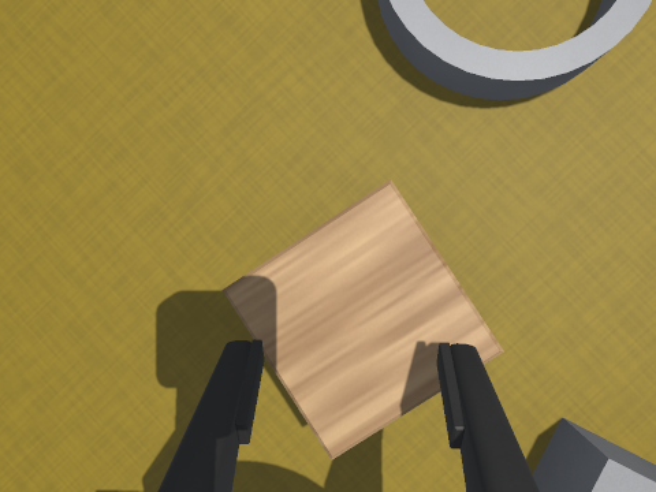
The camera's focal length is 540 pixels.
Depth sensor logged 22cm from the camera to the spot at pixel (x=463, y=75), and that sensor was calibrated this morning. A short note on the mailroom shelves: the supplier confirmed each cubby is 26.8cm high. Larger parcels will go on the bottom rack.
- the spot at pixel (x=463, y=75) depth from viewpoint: 22cm
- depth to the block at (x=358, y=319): 17.9cm
